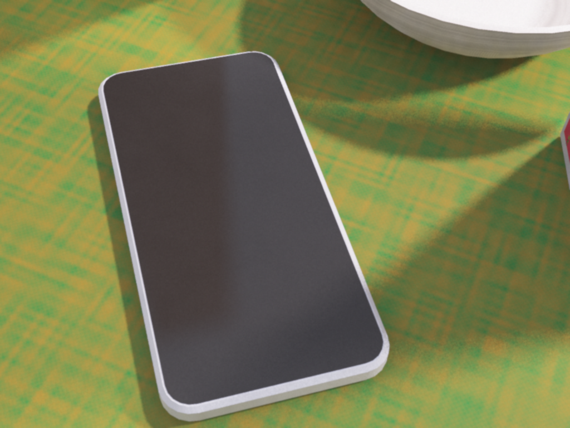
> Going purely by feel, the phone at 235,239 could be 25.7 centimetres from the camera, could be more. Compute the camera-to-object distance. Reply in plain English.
27.2 centimetres from the camera.
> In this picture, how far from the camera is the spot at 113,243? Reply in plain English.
That's 28 centimetres.
